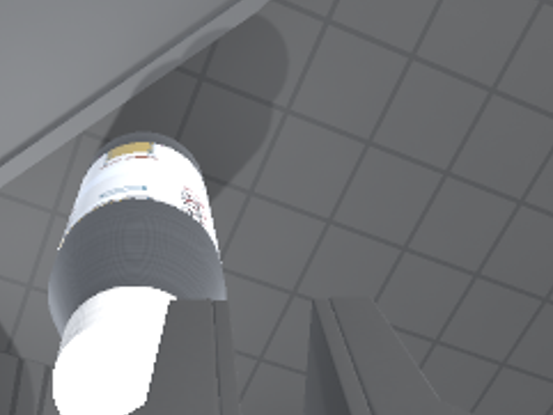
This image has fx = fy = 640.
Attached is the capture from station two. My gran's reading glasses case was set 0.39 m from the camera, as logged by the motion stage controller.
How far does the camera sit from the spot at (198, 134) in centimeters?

22.3 centimetres

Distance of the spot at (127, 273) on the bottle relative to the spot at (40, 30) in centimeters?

10.8 centimetres

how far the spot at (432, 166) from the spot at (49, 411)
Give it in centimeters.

18 centimetres

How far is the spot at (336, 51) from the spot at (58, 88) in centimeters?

9.4 centimetres

